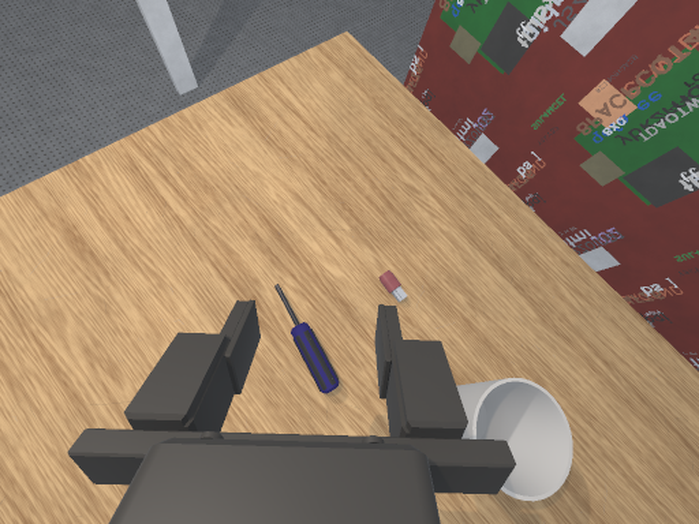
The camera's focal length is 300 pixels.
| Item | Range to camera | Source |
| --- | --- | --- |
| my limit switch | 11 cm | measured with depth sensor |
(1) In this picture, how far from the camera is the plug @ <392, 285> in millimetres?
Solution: around 358 millimetres
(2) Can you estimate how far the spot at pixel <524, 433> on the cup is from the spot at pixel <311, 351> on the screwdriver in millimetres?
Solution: around 221 millimetres
